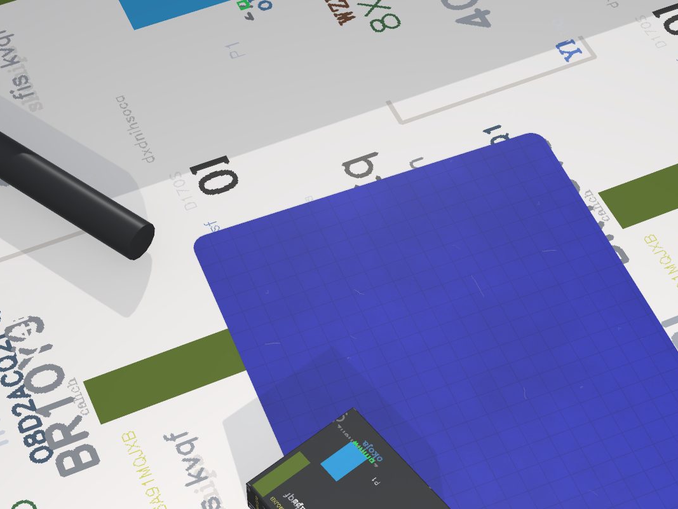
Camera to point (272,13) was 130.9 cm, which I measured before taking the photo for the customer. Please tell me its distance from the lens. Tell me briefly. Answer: Based on your figure, 130.9 cm.
